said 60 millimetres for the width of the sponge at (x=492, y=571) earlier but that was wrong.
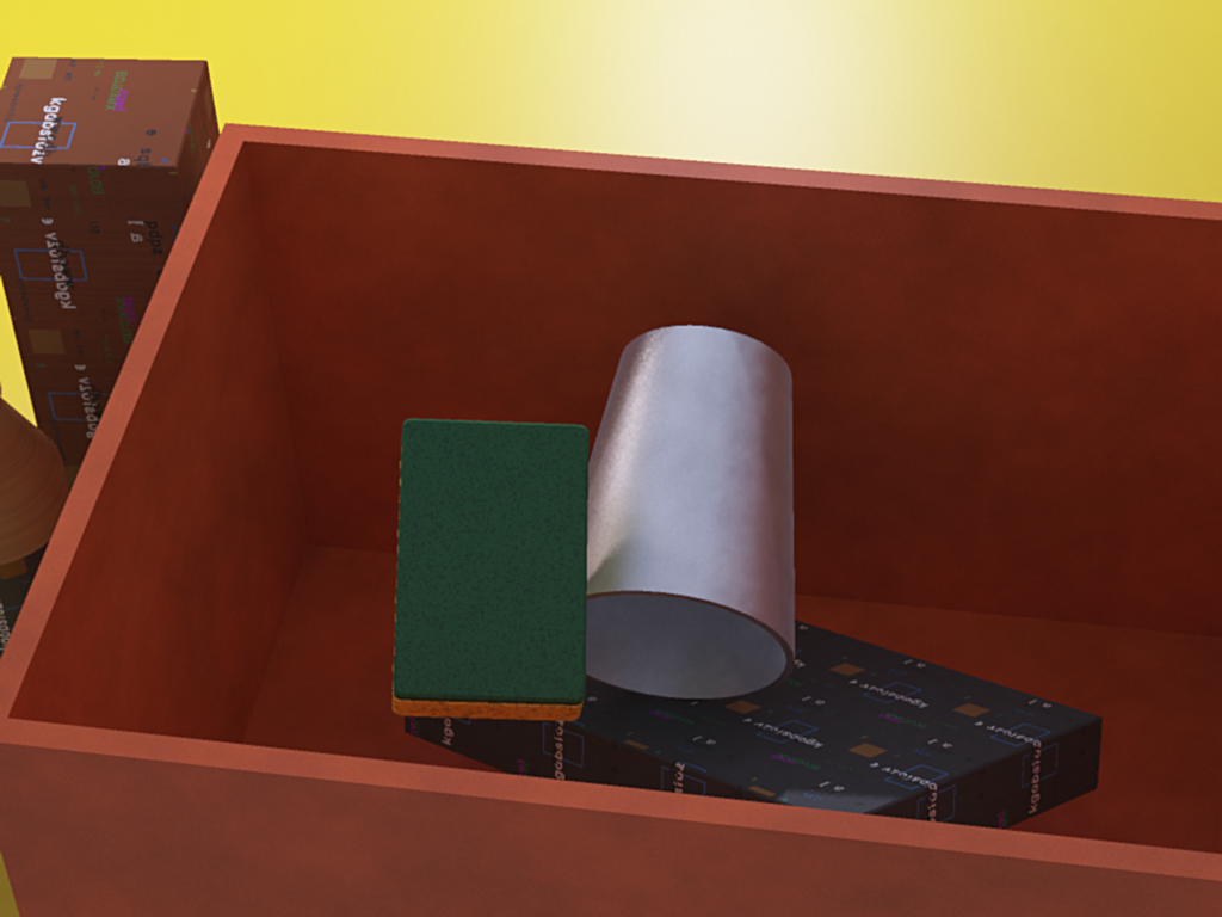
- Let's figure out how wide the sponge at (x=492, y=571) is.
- 62 millimetres.
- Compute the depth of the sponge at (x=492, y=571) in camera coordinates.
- 1001 millimetres.
